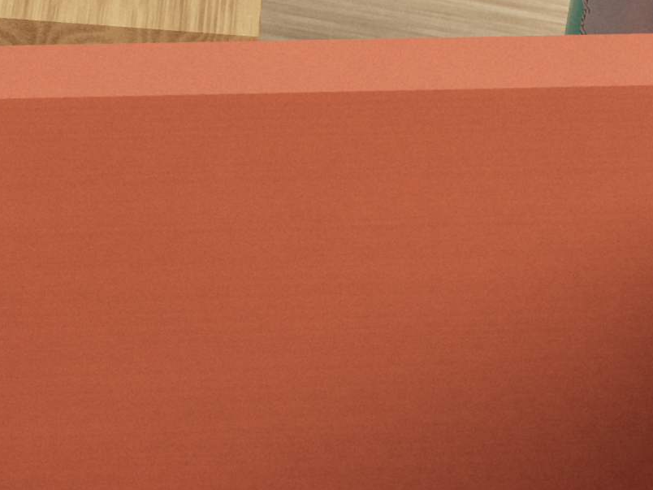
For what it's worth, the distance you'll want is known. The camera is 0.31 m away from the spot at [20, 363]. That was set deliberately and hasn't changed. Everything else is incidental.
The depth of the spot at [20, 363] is 0.31 m.
